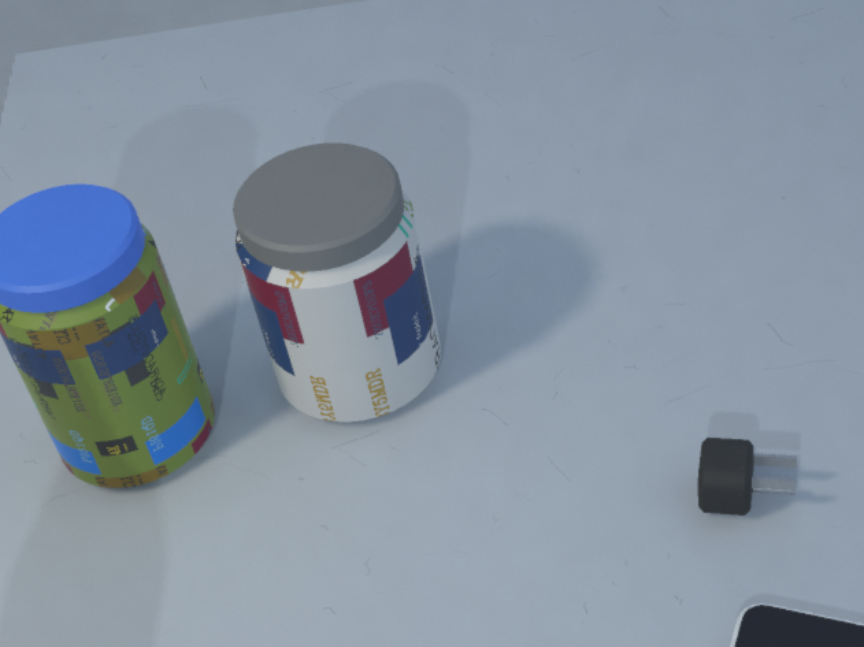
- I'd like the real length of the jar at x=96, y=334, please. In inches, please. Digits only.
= 5.5
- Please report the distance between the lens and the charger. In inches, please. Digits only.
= 24.6
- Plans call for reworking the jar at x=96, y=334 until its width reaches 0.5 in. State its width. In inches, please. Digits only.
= 2.9
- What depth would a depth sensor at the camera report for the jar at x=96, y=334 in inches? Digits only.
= 24.4
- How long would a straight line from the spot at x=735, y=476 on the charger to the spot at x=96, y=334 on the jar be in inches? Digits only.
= 10.8
